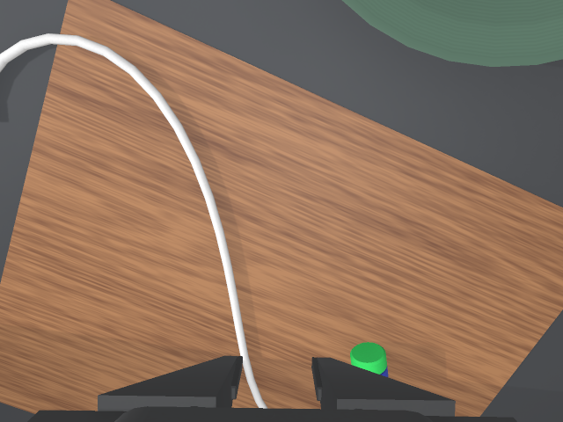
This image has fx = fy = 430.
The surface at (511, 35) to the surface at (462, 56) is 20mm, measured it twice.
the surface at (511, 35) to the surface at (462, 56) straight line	20mm.
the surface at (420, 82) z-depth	182mm.
